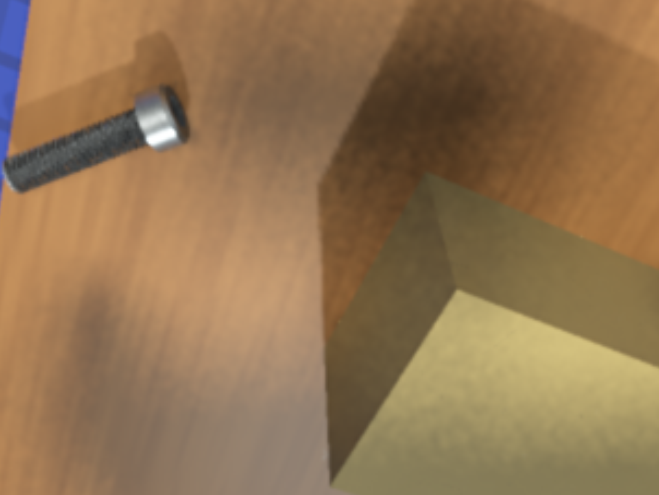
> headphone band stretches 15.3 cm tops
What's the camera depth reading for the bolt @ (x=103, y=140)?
17.8 cm
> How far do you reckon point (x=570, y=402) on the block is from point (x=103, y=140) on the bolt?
10.1 cm
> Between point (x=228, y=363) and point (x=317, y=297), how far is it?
2.8 cm
